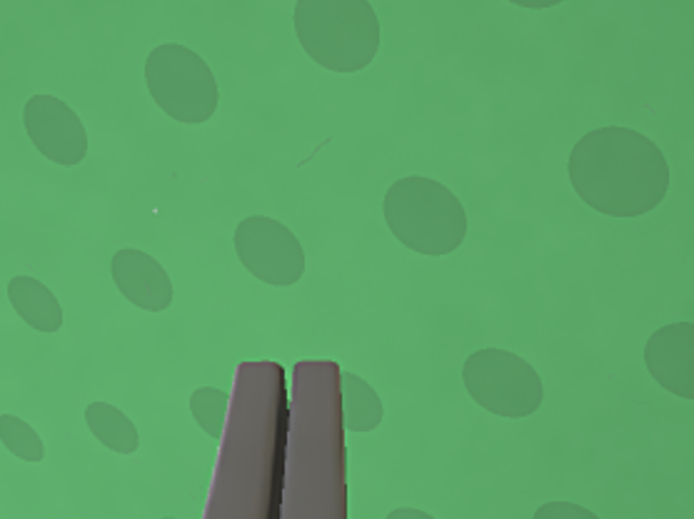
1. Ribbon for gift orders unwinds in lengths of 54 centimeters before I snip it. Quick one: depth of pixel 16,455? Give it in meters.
roughly 0.309 m
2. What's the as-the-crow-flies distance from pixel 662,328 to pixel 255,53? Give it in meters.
roughly 0.092 m
